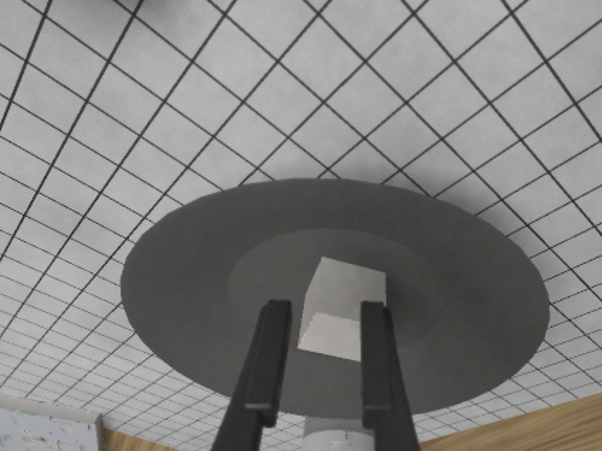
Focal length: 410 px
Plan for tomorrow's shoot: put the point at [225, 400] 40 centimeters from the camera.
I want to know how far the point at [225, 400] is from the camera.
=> approx. 29.8 centimeters
